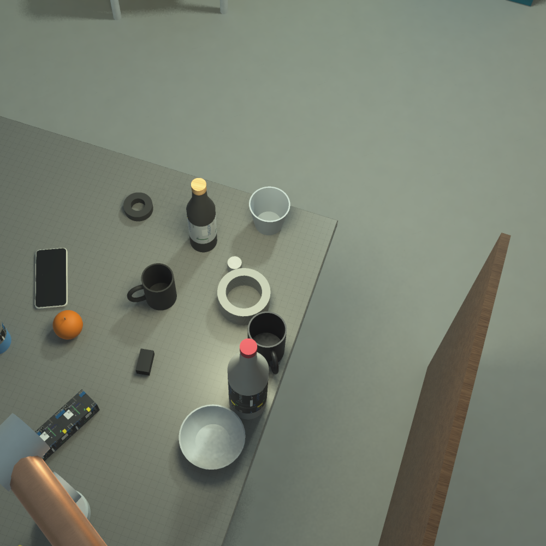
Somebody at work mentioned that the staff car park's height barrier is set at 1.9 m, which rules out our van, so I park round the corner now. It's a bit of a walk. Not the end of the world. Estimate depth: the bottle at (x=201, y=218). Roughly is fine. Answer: 1.8 m
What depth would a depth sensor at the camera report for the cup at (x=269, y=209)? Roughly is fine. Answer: 1.9 m
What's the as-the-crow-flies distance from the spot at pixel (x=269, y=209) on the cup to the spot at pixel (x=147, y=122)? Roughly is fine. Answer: 1.1 m
